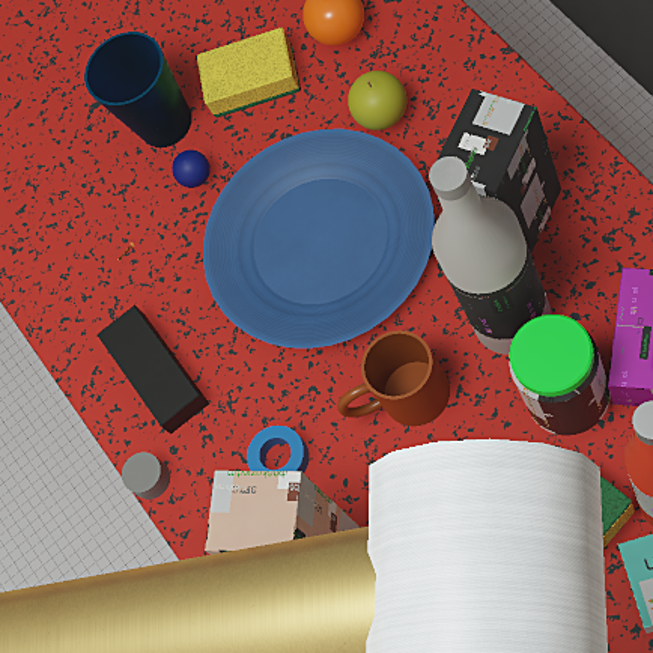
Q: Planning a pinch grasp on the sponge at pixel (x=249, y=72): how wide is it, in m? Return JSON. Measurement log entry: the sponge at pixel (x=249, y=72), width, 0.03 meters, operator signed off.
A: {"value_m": 0.03}
